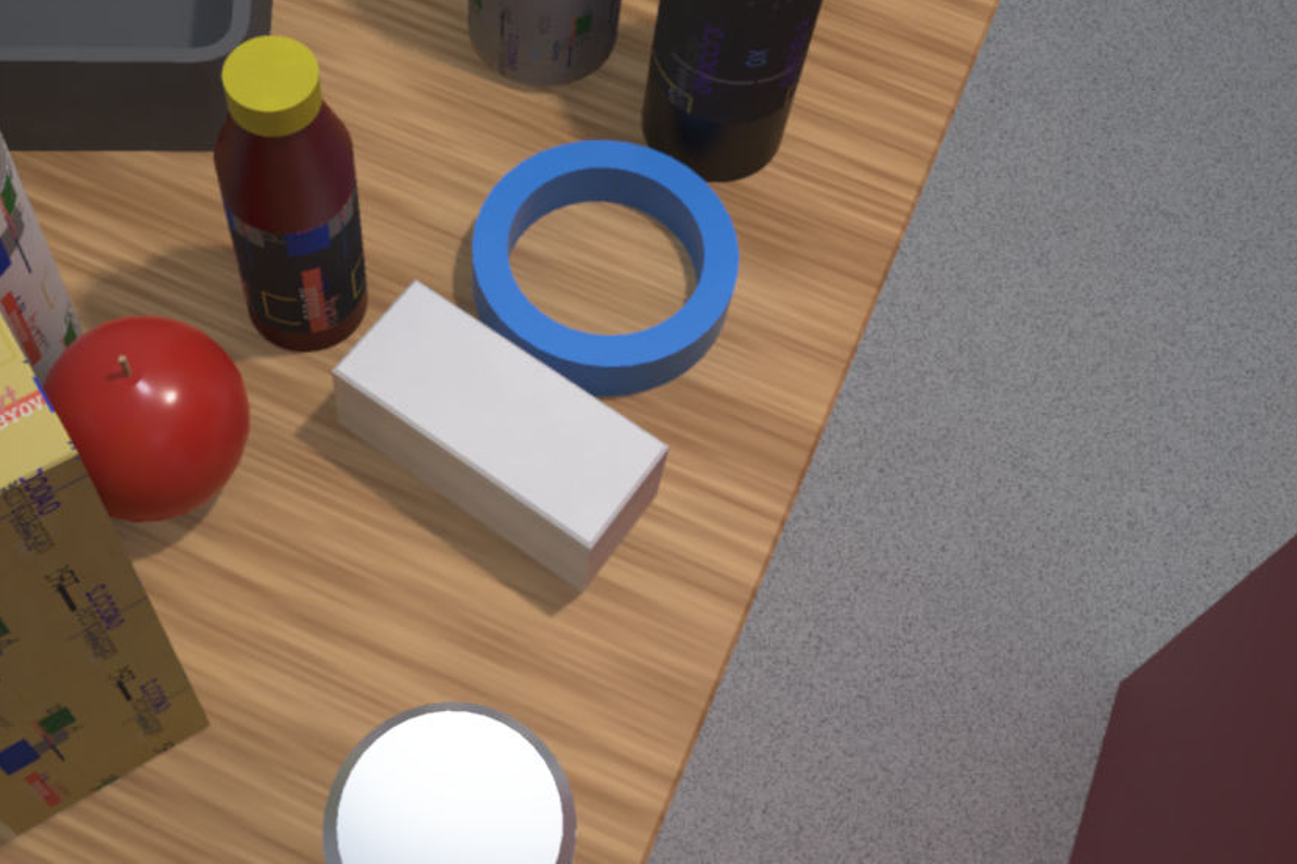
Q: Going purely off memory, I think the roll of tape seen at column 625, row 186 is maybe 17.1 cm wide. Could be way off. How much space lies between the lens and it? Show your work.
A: Real size ≈ 10.5 cm
Edges: (494, 186), (718, 333)
Size in the image = √((718 - 494)² + (333 - 186)²) = 268 px
Focal length ≈ 1610 px
Depth = focal length × real size / size in the image = 1610 × 10.5 / 268 = 63.1 cm
